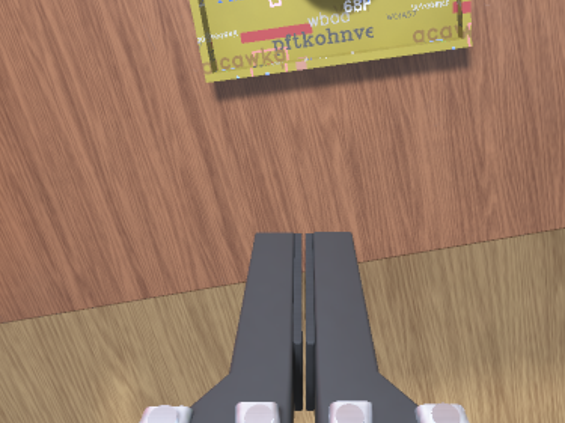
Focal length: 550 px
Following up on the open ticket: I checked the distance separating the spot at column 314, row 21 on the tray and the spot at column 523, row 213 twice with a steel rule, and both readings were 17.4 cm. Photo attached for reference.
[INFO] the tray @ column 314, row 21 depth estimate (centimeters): 30.6
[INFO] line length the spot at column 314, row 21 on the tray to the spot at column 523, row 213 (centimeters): 17.4
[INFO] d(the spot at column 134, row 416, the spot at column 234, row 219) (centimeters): 127.6
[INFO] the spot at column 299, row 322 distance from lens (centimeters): 8.8
